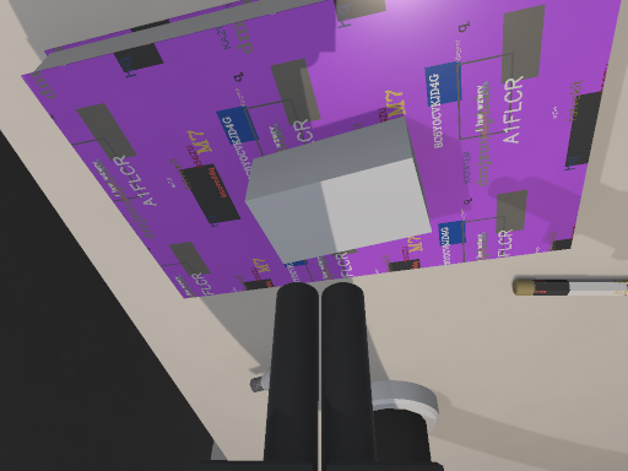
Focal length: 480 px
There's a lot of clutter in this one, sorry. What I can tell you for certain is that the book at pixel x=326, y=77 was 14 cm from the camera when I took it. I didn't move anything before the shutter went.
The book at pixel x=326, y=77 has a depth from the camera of 14 cm.
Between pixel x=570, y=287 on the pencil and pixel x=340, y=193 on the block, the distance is 14.3 cm.
